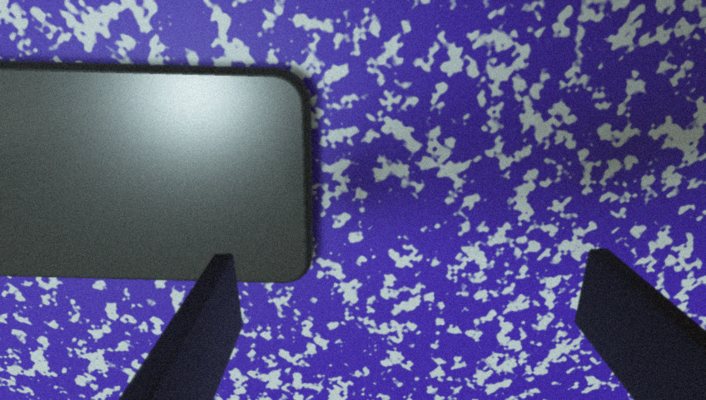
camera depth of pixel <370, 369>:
0.161 m
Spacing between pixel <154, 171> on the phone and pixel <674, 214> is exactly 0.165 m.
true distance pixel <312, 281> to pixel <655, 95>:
0.121 m
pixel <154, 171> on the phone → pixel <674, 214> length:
0.165 m
